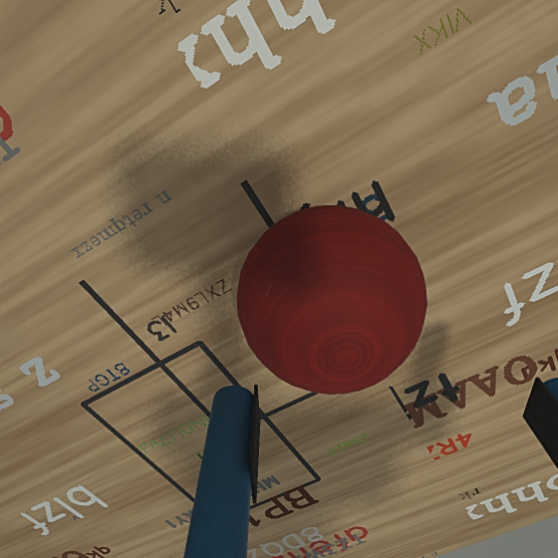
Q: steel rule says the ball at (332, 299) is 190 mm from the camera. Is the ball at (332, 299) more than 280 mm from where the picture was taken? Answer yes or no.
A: No.
